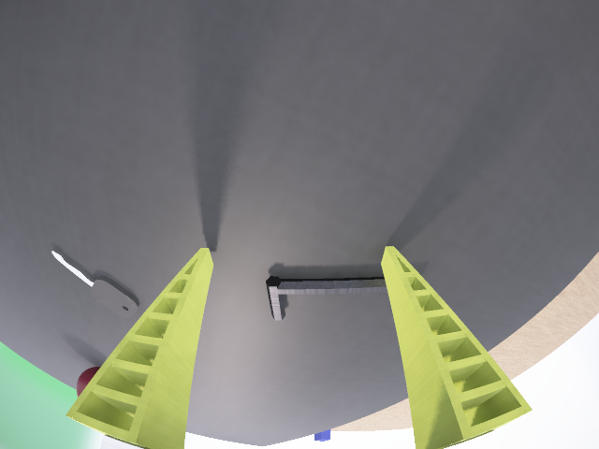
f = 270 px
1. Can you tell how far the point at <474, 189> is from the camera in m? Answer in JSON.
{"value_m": 0.08}
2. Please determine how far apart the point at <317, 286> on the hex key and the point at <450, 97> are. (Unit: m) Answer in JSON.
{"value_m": 0.08}
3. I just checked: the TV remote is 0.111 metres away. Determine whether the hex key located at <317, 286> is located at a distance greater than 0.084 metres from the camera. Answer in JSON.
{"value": true}
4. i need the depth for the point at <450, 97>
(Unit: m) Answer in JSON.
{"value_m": 0.063}
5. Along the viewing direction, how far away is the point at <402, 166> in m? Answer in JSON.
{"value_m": 0.076}
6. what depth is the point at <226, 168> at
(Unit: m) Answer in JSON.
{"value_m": 0.078}
